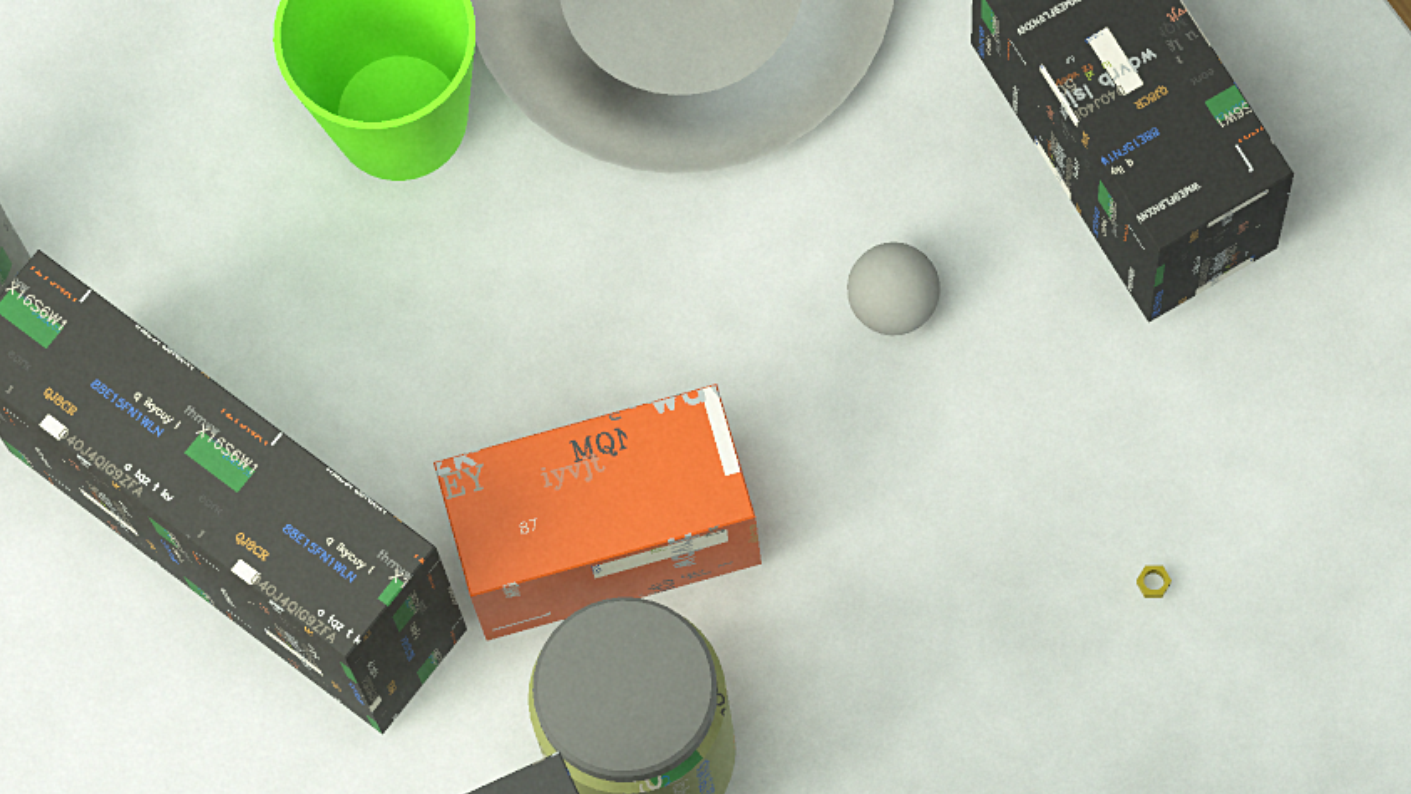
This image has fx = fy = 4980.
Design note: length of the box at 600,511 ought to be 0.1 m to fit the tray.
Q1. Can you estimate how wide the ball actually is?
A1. 0.04 m, roughly.

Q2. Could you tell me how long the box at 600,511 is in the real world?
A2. About 0.12 m.

